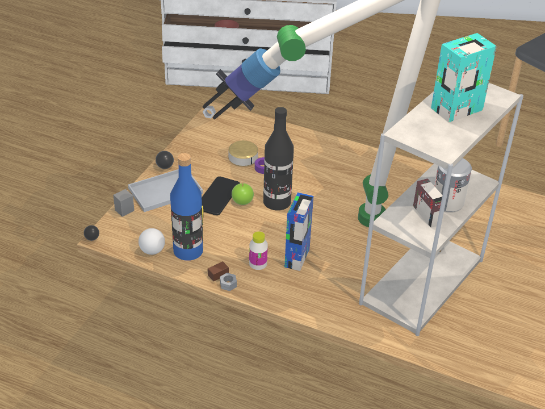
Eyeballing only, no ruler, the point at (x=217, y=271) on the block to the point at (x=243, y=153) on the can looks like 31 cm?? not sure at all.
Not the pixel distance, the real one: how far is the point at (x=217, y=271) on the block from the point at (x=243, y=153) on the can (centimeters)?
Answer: 47 cm
